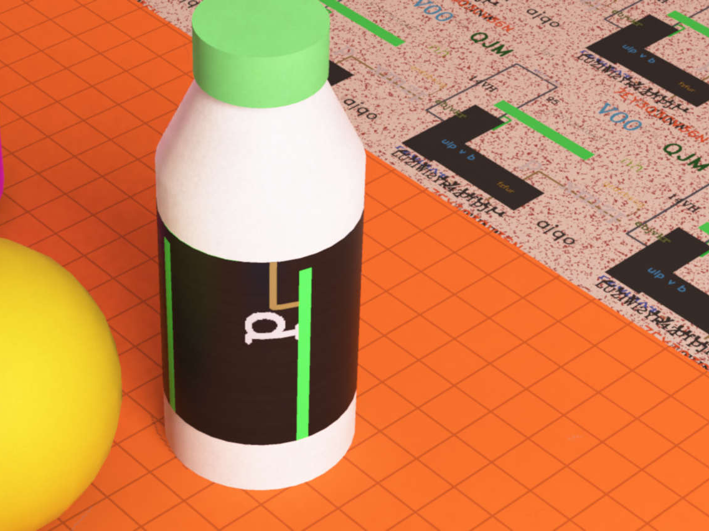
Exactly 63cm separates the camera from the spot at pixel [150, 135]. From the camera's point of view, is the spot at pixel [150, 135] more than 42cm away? Yes.
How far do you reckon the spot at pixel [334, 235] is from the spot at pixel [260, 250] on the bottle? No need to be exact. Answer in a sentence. The distance from the spot at pixel [260, 250] on the bottle to the spot at pixel [334, 235] is 2cm.
